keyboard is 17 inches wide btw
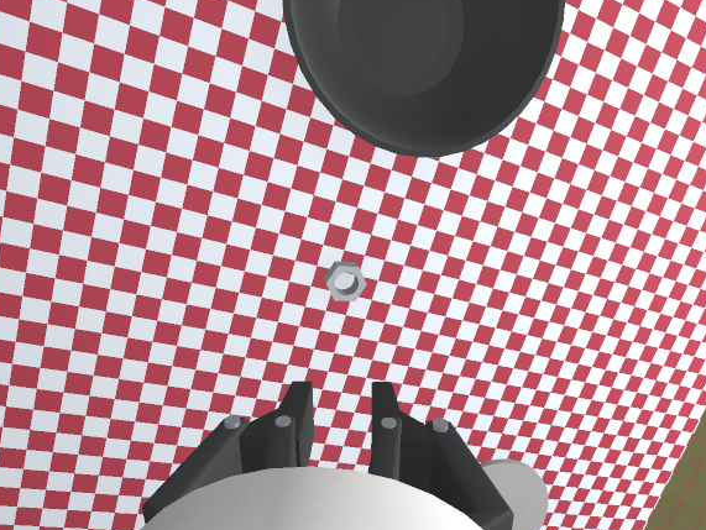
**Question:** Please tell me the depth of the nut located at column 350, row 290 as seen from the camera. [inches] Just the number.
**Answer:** 9.5

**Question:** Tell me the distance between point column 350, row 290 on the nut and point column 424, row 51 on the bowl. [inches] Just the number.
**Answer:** 5

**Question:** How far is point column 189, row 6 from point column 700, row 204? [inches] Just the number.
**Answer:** 12.5

